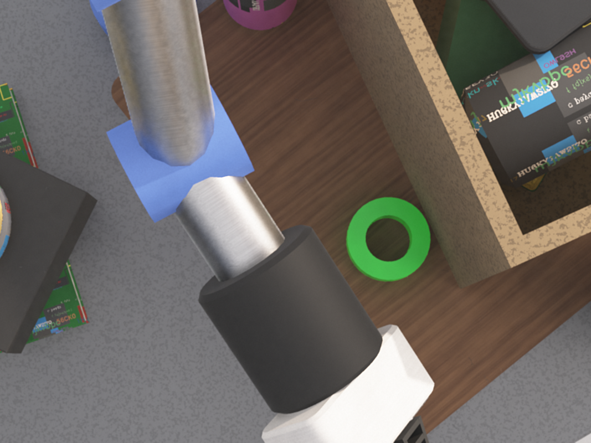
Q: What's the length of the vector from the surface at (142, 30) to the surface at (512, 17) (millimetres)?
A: Approximately 270 mm
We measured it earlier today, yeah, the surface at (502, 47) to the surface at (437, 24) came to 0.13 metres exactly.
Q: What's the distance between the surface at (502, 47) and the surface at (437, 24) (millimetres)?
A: 130 mm
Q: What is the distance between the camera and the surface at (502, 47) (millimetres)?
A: Approximately 826 mm
